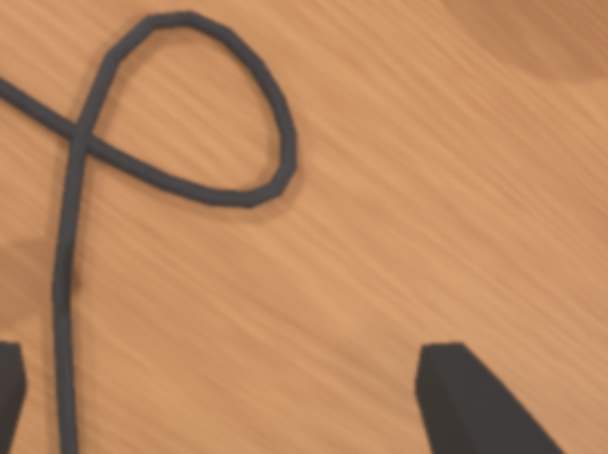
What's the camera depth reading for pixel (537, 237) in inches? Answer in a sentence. The range from the camera to pixel (537, 237) is 9 inches.
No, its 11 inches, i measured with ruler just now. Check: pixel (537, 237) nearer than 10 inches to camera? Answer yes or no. No
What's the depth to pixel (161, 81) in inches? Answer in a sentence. Relative to the camera, pixel (161, 81) sits at a depth of 10 inches.
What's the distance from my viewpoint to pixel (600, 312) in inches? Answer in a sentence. Pixel (600, 312) is at a depth of 11 inches.
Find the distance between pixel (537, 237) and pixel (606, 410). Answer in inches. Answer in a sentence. A straight line from pixel (537, 237) to pixel (606, 410) would be 3 inches long.
